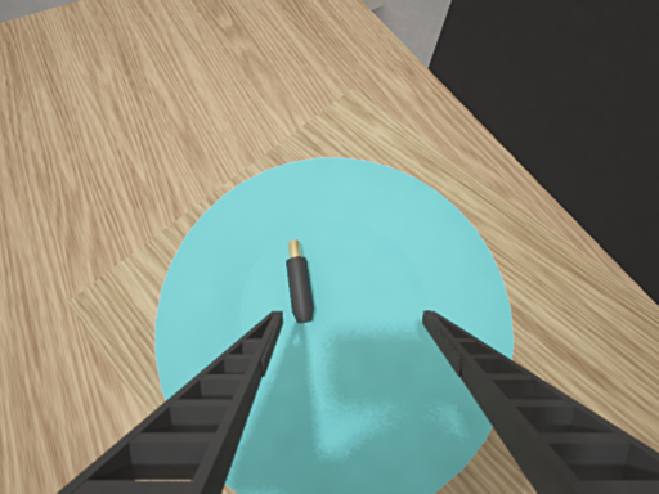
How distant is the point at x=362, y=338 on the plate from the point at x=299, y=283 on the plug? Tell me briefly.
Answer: They're about 2.1 inches apart.
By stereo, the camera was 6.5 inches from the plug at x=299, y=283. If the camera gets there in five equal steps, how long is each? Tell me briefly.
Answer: That would be 1.3 inches.
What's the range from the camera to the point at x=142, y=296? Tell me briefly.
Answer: 7 inches from the camera.
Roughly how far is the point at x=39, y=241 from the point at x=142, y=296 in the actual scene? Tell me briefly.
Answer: 3.3 inches
